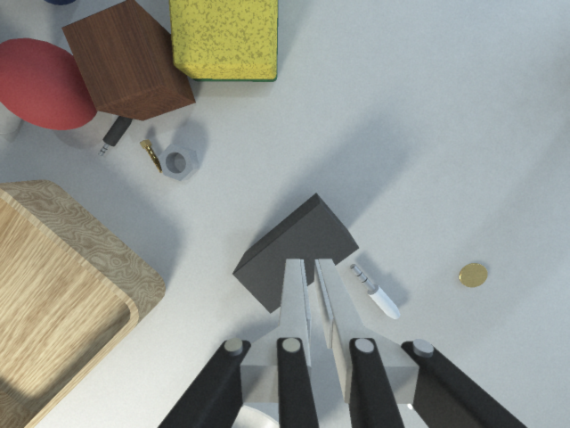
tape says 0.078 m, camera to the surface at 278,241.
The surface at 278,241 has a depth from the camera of 0.078 m.
